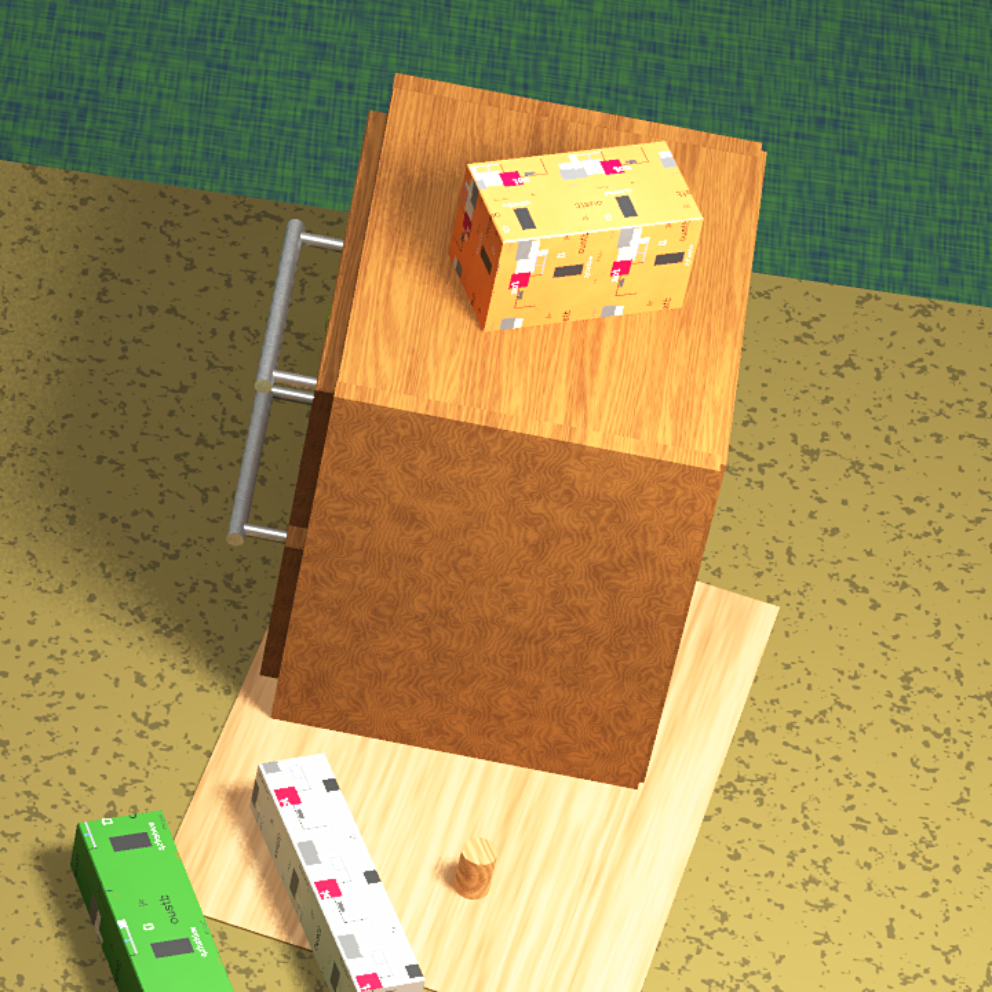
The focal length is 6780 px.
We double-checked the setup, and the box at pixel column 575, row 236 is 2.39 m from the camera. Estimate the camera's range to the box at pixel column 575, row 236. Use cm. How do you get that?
Depth ≈ 239.0 cm, as given
There's nothing to calculate: the depth is 239.0 cm.
